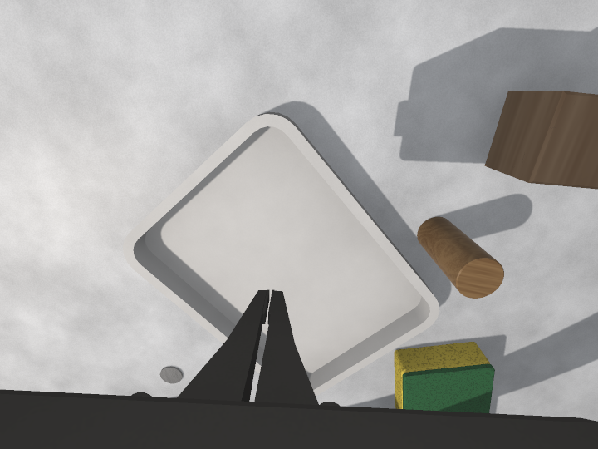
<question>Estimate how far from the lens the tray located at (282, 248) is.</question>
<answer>I'd say 24.8 cm.</answer>
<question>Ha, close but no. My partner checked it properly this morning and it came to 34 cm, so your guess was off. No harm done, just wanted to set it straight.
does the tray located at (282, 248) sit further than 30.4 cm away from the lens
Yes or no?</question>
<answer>yes</answer>
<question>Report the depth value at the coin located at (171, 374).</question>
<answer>Depth: 41 cm.</answer>
